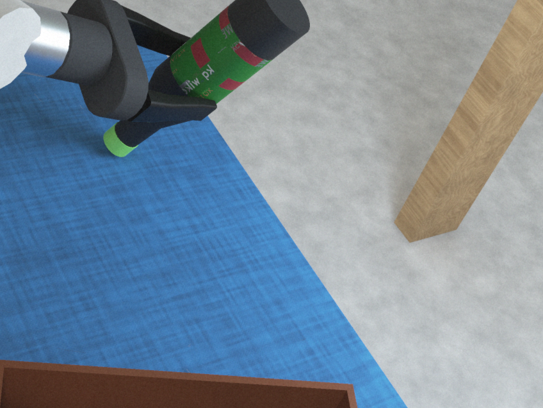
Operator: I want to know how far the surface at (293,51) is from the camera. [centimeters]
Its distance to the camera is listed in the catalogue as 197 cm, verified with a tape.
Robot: 197
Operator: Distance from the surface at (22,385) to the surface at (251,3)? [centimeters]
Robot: 29.2
